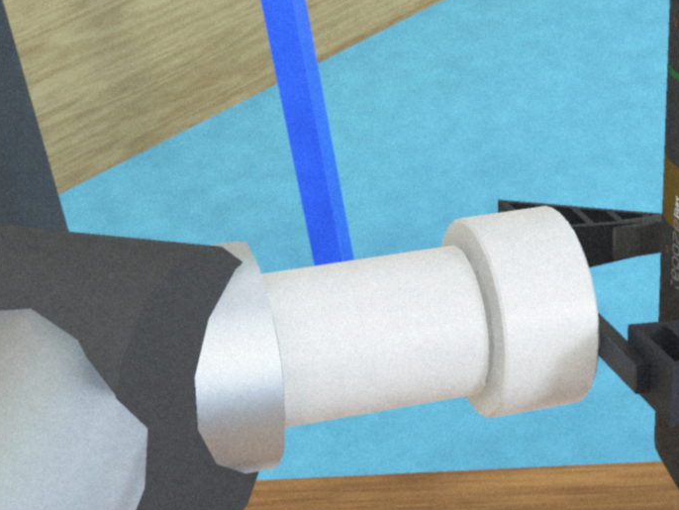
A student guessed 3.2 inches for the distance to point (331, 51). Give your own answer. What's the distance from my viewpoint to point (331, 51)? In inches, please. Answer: About 133.2 inches
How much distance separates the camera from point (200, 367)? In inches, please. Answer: About 22 inches
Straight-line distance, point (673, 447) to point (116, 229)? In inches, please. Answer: About 91.5 inches
